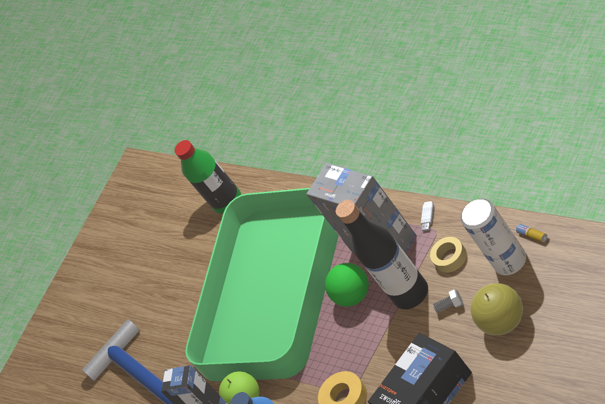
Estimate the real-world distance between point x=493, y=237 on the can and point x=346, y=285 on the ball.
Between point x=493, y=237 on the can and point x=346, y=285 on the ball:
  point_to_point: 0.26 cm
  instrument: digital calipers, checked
About 0.26 m, going by the photo. Is 0.26 cm a typo?
